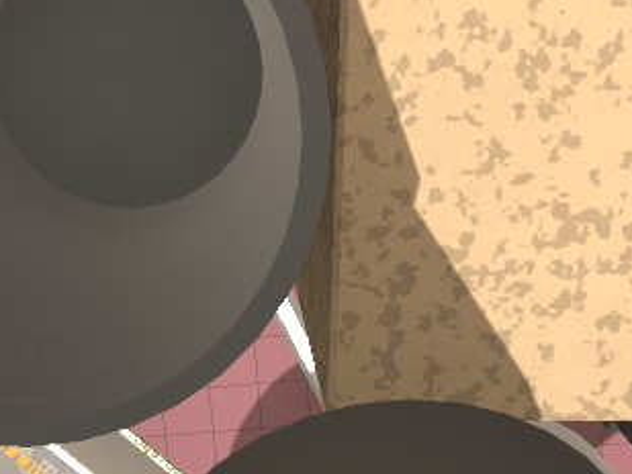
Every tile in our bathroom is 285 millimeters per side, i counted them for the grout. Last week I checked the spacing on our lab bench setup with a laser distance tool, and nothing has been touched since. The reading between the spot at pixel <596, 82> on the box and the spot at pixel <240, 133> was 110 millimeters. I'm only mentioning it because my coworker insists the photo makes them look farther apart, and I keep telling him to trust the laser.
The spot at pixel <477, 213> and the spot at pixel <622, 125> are 20 millimeters apart.
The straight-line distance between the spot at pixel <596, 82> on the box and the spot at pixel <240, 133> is 110 millimeters.
